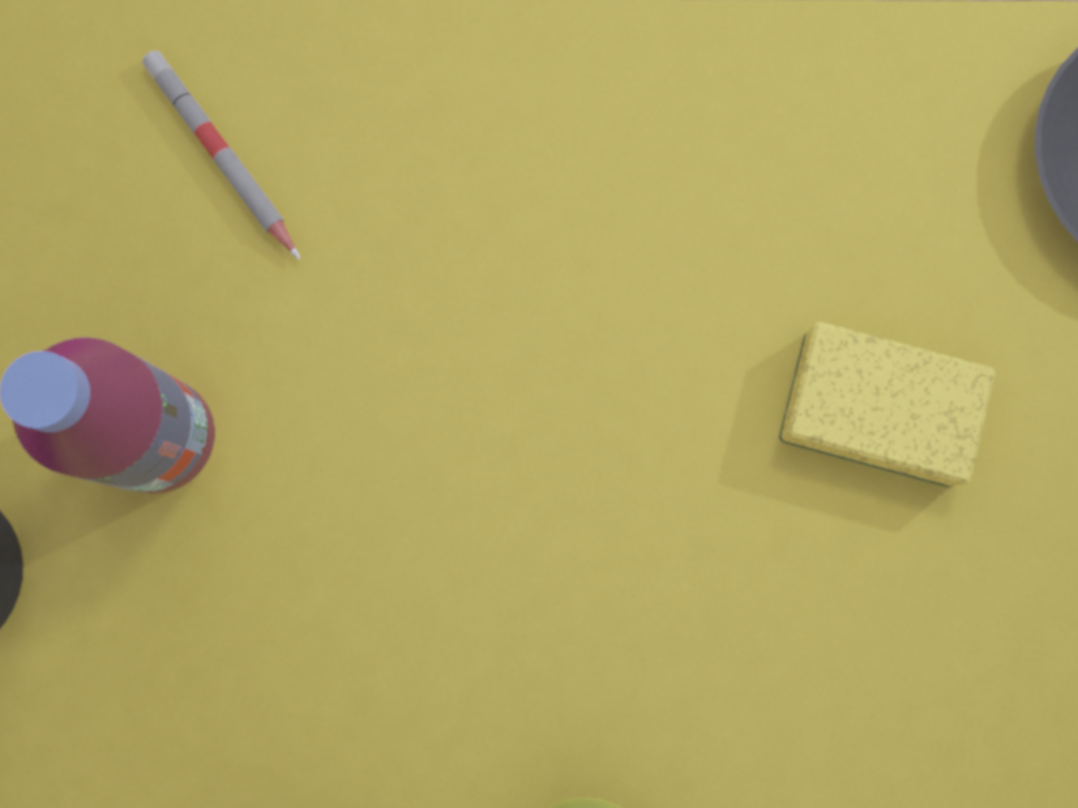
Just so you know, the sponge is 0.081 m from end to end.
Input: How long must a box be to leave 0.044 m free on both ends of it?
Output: 0.169 m
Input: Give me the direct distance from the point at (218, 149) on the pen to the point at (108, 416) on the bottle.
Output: ~0.163 m
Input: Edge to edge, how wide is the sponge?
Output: ~0.053 m
